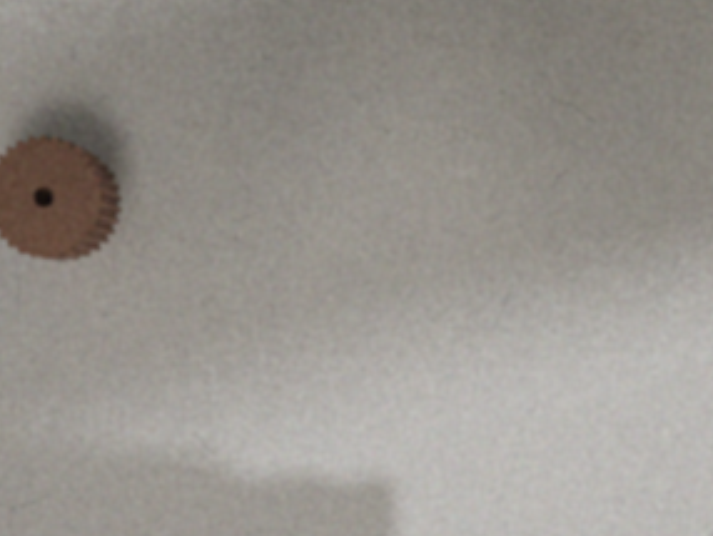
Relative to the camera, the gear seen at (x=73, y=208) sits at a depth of 247 millimetres.
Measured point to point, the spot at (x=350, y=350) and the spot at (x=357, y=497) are 44 millimetres apart.
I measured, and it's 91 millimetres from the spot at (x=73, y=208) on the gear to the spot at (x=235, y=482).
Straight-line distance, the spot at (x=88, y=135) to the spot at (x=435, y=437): 134 millimetres.
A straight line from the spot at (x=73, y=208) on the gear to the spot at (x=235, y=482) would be 91 millimetres long.
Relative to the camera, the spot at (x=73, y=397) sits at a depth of 262 millimetres.
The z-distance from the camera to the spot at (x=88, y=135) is 264 millimetres.
